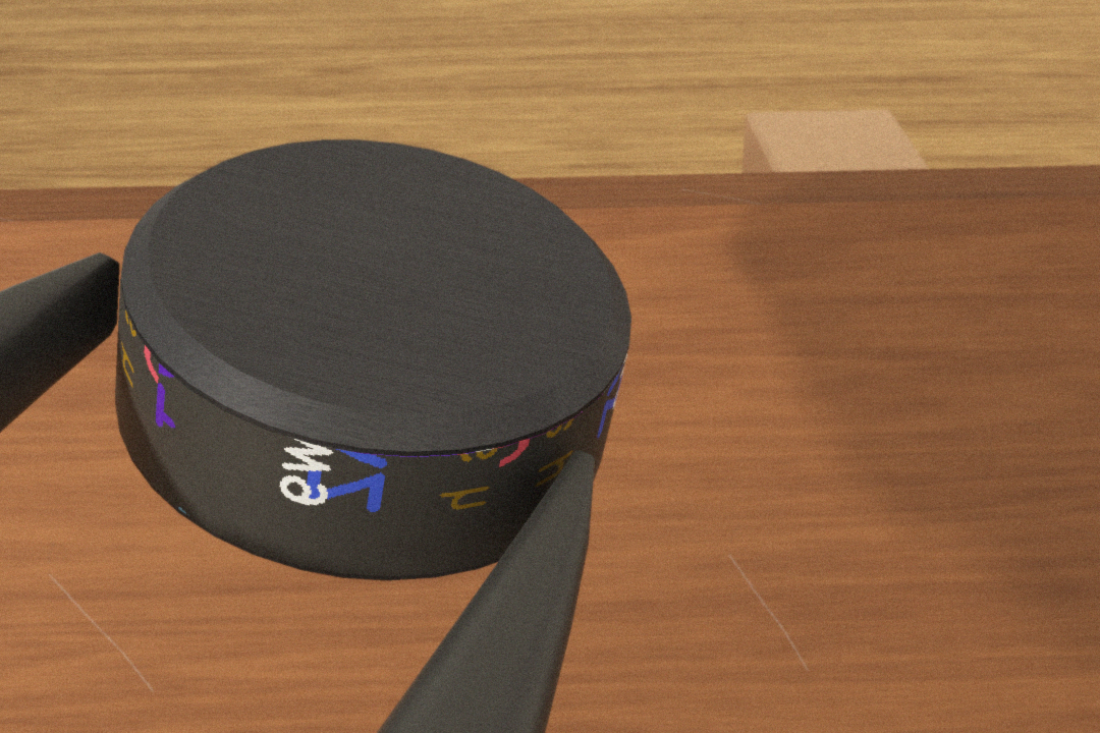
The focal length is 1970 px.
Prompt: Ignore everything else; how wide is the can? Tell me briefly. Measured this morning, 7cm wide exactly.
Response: The stated value is 7cm.

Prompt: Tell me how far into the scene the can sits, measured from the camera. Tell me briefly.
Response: The depth is 26.4cm.

